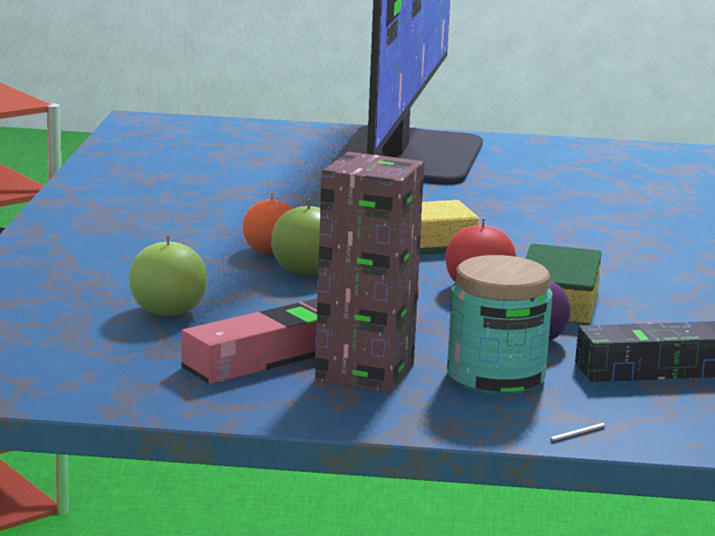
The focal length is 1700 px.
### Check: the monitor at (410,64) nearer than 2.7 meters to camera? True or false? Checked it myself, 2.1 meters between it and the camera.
True.

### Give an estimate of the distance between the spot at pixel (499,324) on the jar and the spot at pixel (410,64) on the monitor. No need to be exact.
Taking depth into account, the spot at pixel (499,324) on the jar and the spot at pixel (410,64) on the monitor are 0.7 meters apart.

